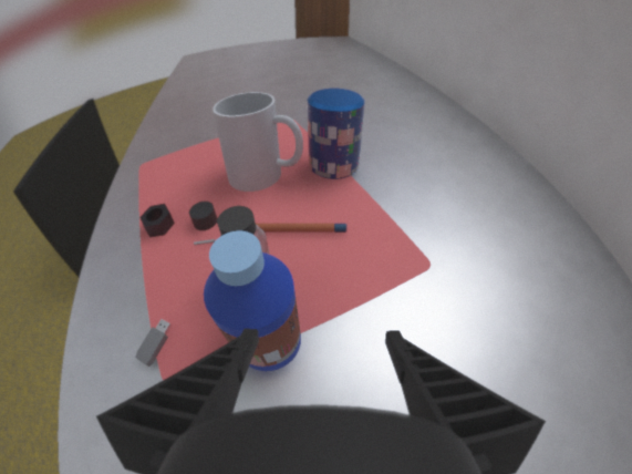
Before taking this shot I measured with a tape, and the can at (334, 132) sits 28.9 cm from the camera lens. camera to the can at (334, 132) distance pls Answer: 28.9 cm
